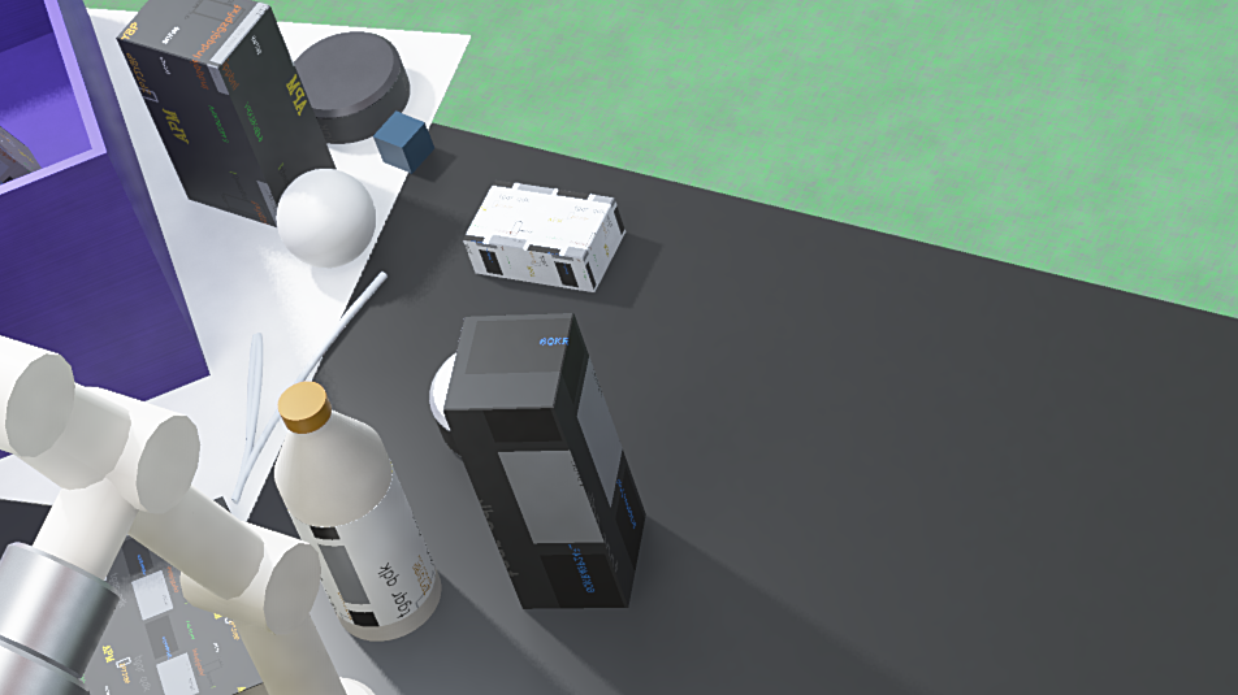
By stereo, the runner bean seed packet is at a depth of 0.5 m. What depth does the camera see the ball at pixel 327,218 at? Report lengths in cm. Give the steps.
Real size ≈ 6.5 cm
Endpoints: (277, 218), (375, 218)
Apparent size = 375 - 277 = 98 px
Focal length ≈ 3940 px
Depth = focal length · real size / apparent size = 3940 · 6.5 / 98 = 261.3 cm
